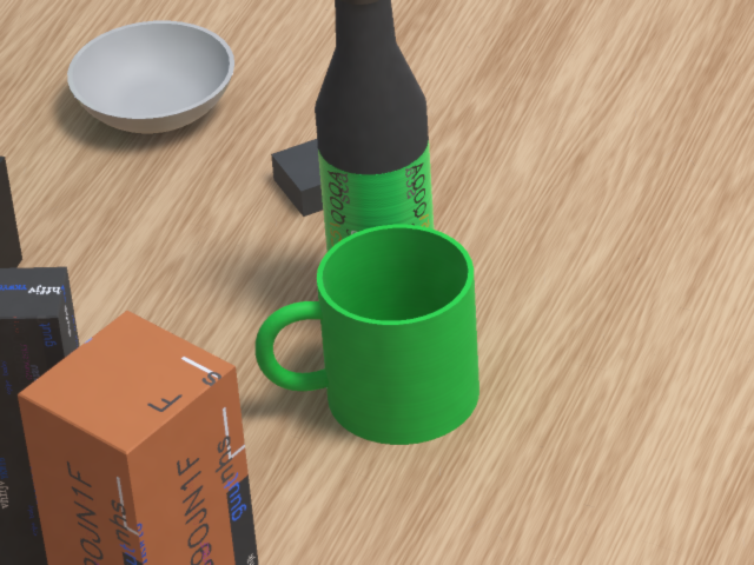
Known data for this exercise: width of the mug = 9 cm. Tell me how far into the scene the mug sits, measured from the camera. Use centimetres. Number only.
119
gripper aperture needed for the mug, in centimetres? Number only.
9
